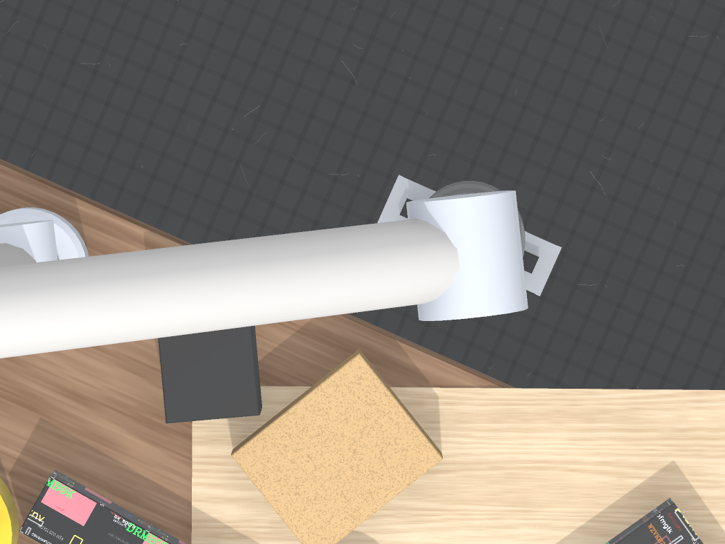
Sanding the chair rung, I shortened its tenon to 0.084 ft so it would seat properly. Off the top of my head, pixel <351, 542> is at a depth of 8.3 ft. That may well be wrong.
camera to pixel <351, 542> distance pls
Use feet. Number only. 8
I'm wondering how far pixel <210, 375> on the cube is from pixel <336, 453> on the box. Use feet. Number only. 0.3
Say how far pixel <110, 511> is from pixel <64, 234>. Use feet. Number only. 0.6
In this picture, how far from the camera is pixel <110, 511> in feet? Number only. 7.9
